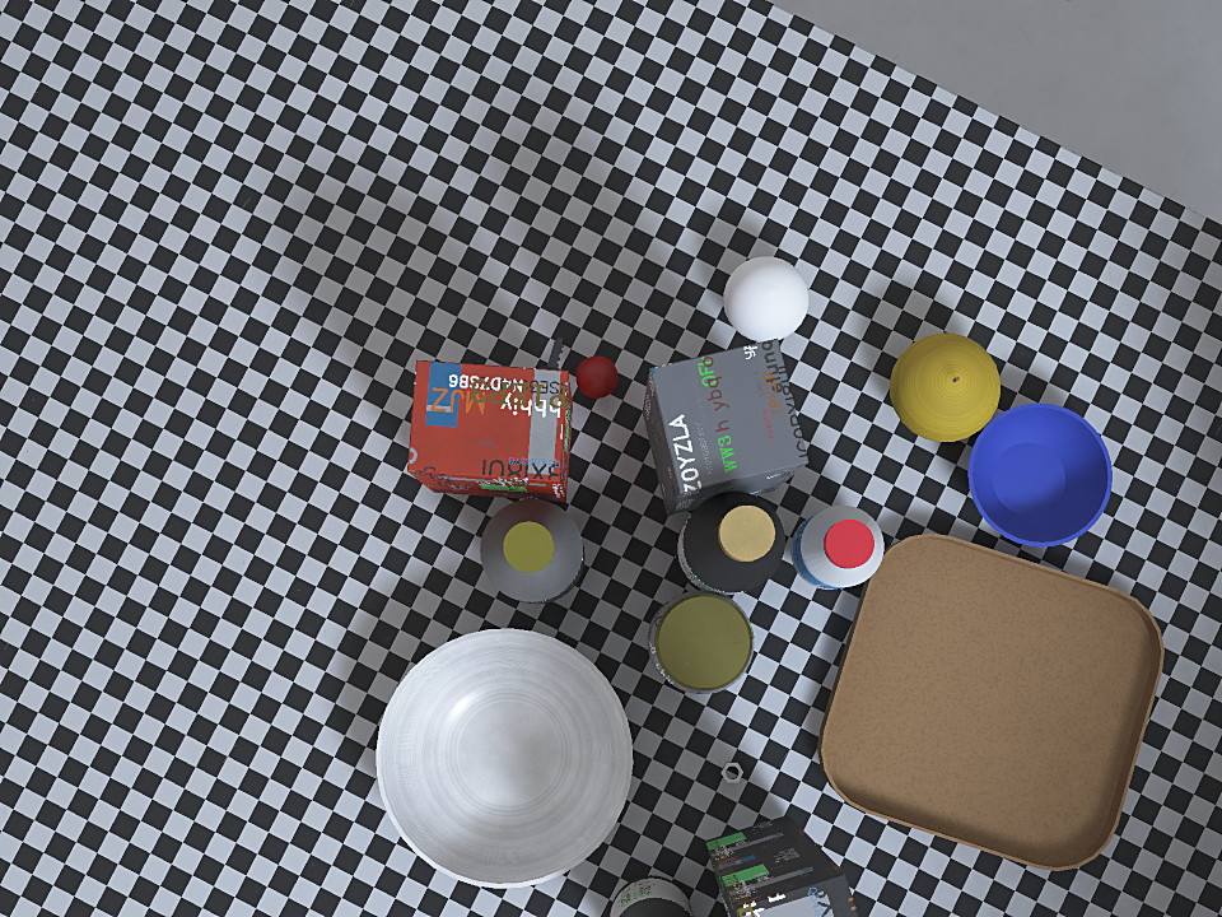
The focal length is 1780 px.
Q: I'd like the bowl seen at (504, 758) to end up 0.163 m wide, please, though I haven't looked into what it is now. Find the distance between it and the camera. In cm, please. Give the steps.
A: Actual span ≈ 16.2 cm
Edge pixels: (378, 765), (632, 751)
Span in pixels = √((632 - 378)² + (765 - 751)²) = 254 px
Distance from the camera = focal length × actual span / span in pixels = 1780 × 16.2 / 254 = 113.5 cm
